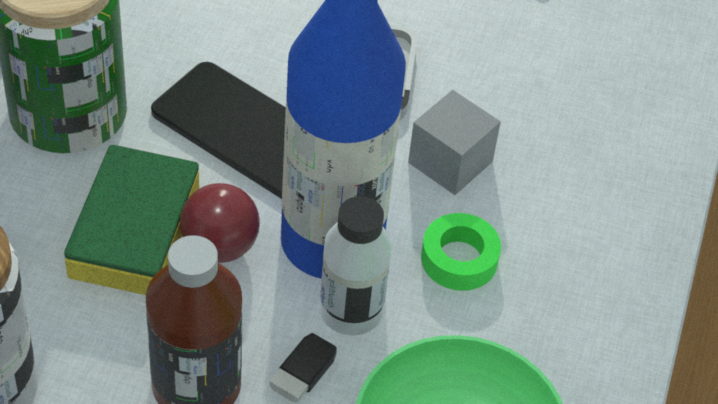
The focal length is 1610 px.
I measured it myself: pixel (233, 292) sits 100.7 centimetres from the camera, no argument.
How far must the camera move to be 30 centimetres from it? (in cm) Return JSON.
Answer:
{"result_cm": 70.7}
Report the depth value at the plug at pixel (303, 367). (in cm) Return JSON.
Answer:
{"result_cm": 108.9}
